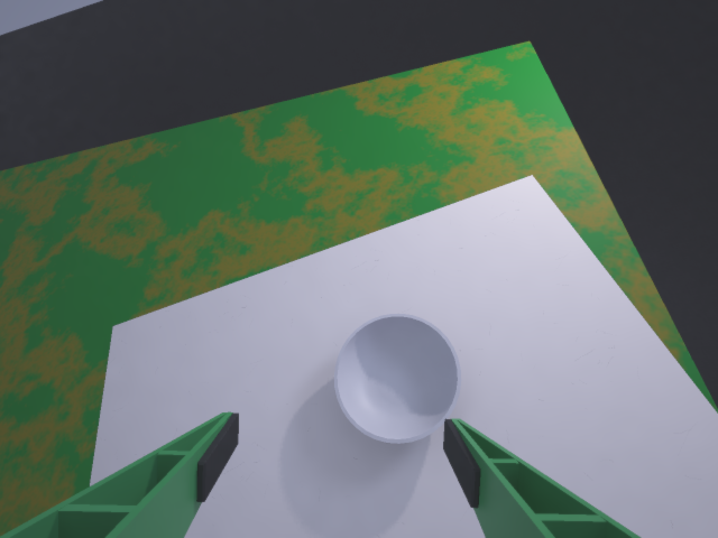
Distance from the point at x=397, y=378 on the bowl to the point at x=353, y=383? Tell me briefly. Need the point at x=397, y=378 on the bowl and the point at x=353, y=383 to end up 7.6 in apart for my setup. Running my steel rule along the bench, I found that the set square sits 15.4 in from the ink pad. Somewhere around 1.6 in.
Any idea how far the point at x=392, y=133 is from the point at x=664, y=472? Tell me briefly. About 17.8 in apart.
